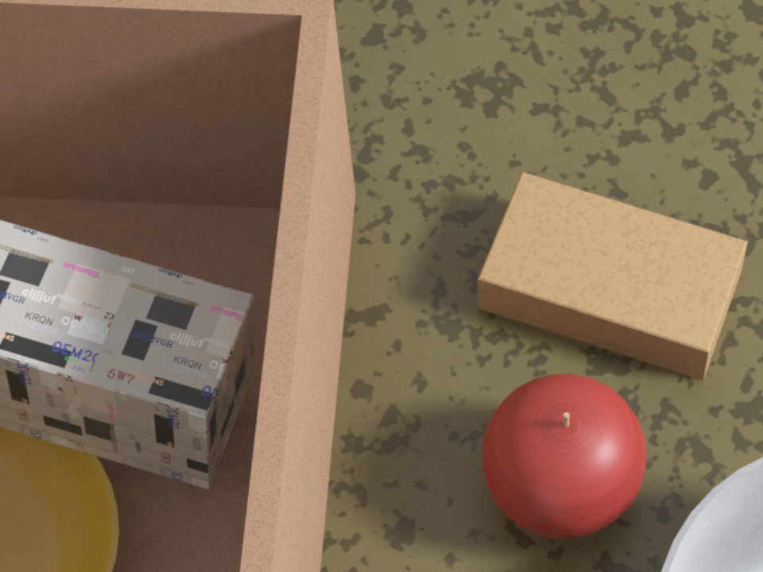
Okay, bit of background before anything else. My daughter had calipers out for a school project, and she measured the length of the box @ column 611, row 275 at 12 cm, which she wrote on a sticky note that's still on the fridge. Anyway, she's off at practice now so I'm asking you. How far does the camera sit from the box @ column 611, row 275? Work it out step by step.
Real size = 12.0 cm, as given
Endpoints: (495, 237), (727, 311)
Size in pixels = sqrt((727 - 495)^2 + (311 - 237)^2) = 244 px
Focal length: about 2190 px
Distance = focal length * real size / size in pixels = 2190 * 12.0 / 244 = 107.7 cm
